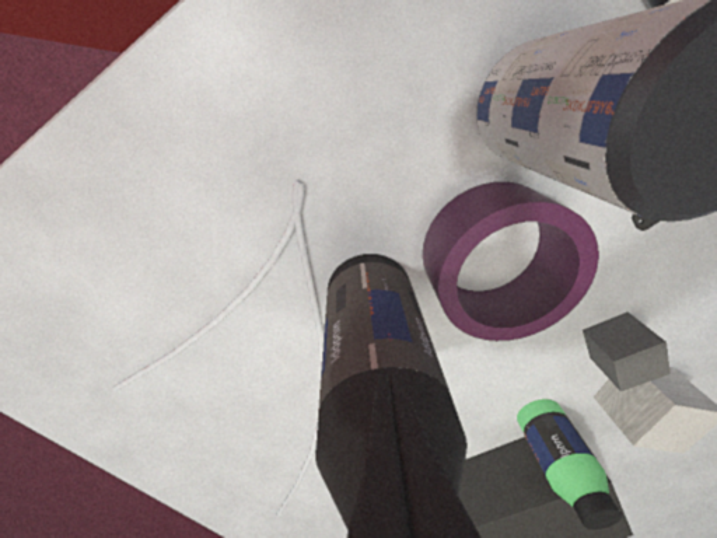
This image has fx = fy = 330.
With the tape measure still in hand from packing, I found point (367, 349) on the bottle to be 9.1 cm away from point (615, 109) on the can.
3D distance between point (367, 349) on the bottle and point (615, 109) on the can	9.1 cm
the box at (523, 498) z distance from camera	23 cm
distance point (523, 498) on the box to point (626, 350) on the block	12.5 cm
